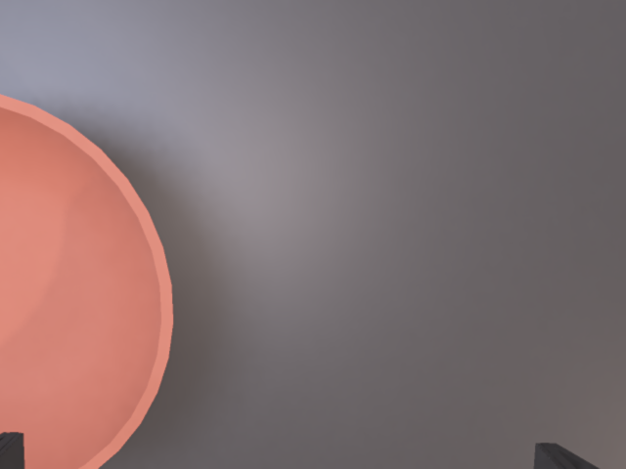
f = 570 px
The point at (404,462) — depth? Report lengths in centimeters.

18 cm

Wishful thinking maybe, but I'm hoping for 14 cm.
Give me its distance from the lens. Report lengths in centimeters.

18 cm

